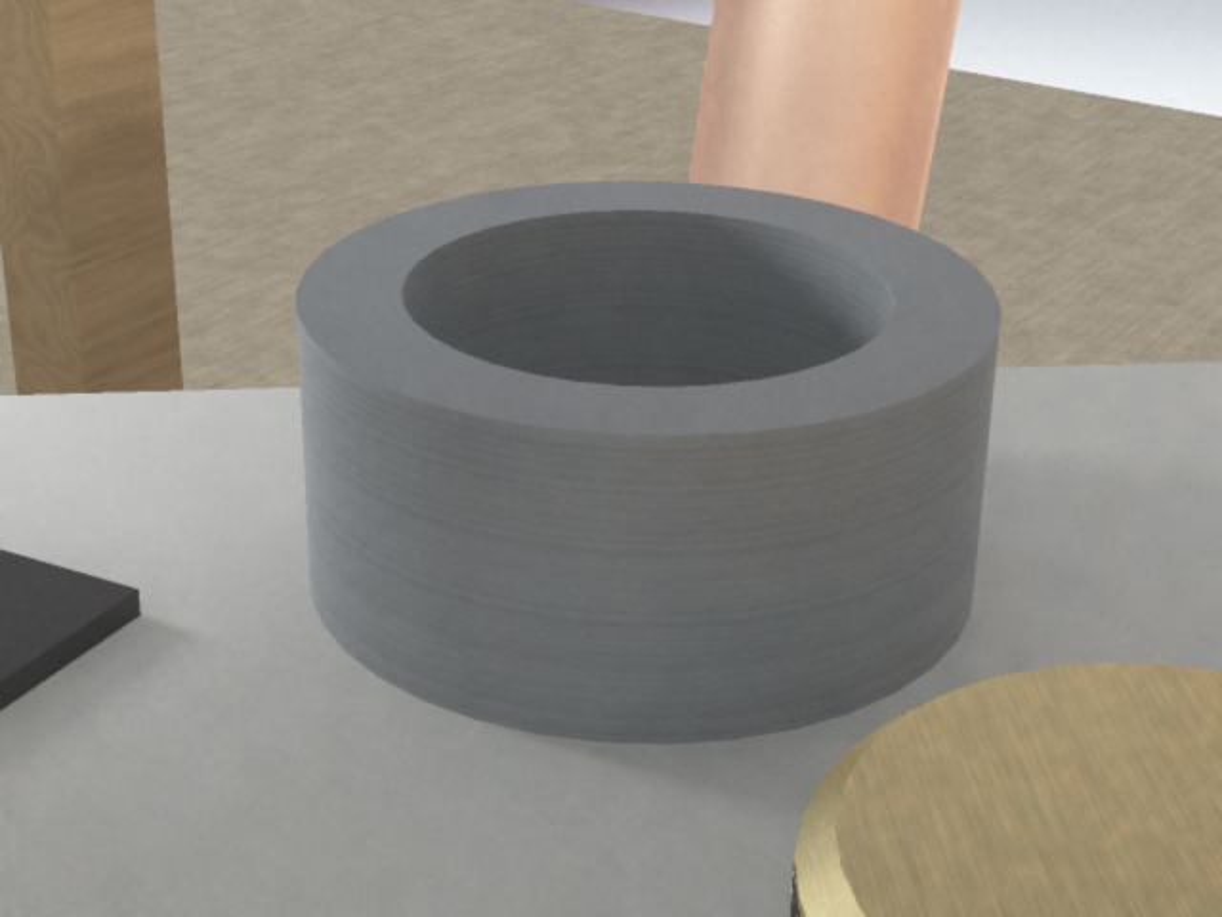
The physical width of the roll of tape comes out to 10.2 centimeters.
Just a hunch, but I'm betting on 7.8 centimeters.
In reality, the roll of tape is 10.2 centimeters wide.
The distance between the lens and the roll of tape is 28.6 centimeters.
